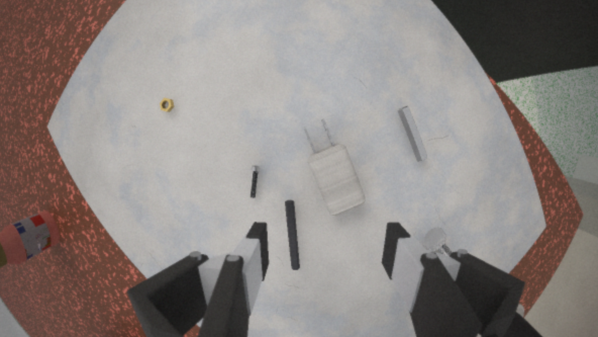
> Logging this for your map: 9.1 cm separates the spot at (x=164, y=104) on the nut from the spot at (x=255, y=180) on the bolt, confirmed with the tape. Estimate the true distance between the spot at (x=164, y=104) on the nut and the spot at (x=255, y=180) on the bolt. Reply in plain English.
The answer is 9.1 cm.
